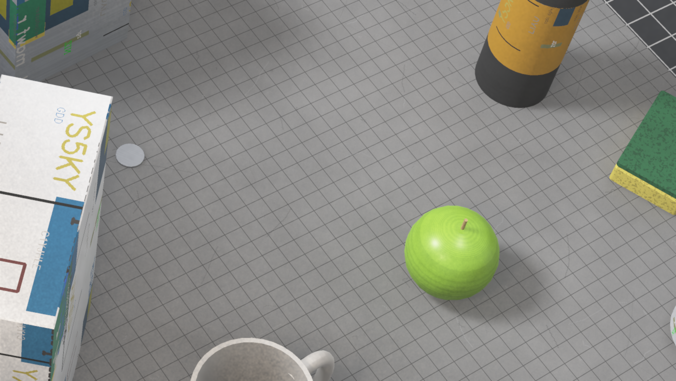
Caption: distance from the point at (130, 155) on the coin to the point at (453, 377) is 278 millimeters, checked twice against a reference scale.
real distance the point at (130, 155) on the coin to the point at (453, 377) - 278 millimeters
